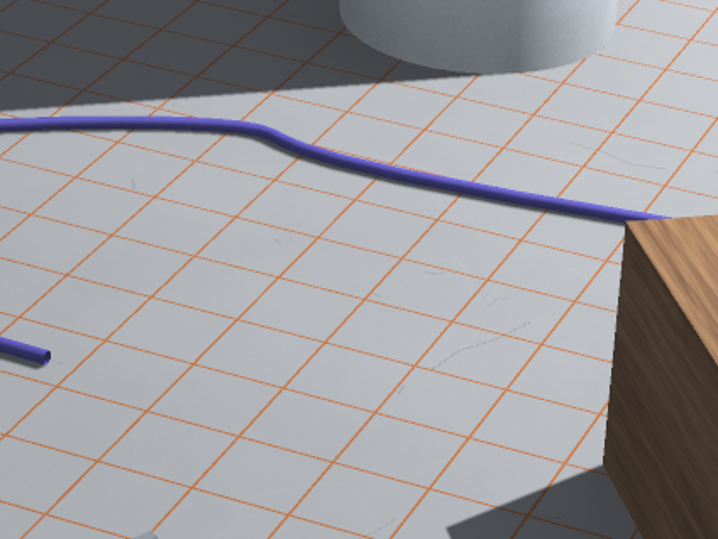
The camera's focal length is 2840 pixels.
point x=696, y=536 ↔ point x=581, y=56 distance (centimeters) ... 25.1
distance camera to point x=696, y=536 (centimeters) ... 53
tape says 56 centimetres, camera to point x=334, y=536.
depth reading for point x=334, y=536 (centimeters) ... 56
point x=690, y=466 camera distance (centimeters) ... 53.1
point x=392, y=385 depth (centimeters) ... 61
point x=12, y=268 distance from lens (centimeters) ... 64.8
